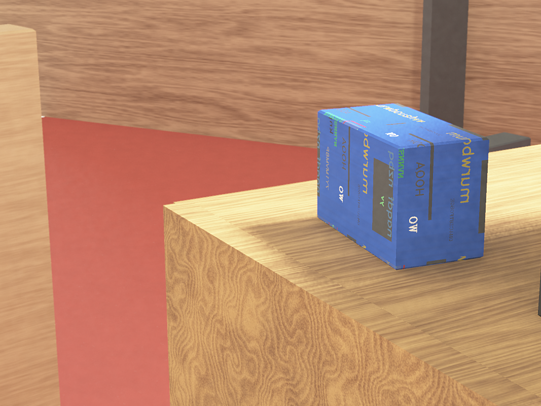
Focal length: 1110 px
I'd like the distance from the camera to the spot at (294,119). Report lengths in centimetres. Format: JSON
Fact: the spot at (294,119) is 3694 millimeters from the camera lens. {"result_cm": 369.4}
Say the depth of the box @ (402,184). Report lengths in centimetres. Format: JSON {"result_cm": 30.2}
